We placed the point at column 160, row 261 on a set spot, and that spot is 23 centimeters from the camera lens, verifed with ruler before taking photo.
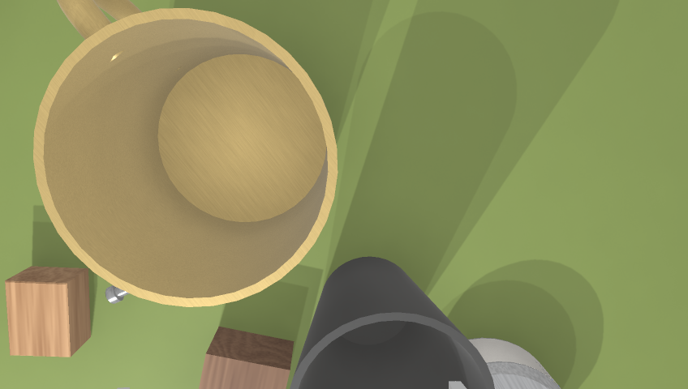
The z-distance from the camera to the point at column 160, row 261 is 23 centimeters.
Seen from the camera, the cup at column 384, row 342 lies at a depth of 35 centimeters.
